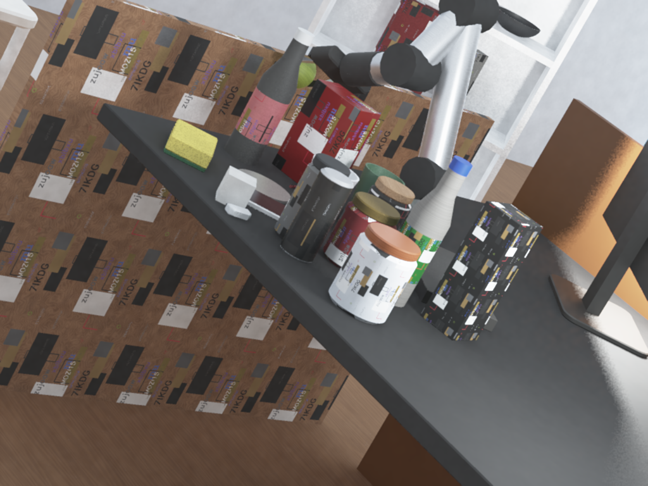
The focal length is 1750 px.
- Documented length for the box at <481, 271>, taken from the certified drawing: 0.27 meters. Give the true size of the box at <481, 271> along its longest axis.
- The span of the box at <481, 271> along its longest direction is 0.27 meters.
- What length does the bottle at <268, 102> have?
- The true length of the bottle at <268, 102>, not its pixel size, is 0.3 meters.
